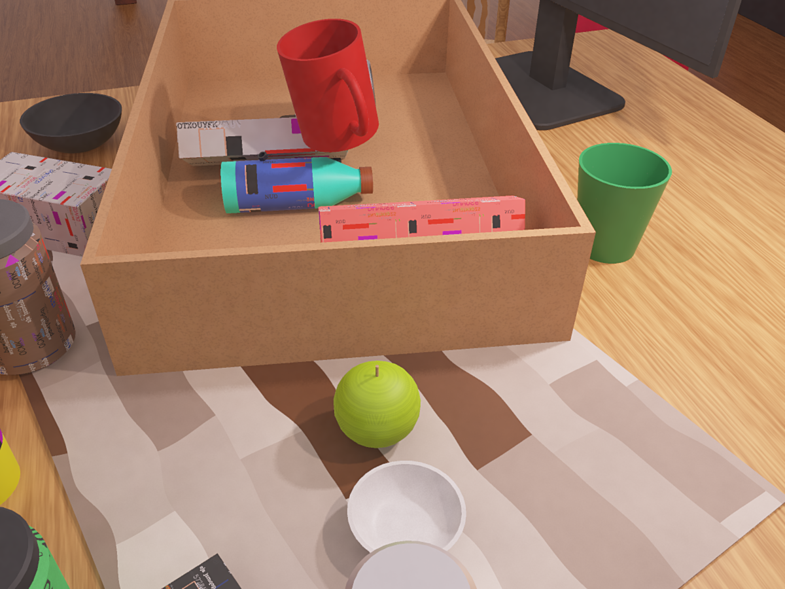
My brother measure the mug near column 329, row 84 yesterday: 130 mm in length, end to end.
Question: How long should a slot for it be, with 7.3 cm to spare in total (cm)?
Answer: 20.3 cm

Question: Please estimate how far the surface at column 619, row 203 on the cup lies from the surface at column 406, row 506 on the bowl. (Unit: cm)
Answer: About 35.3 cm

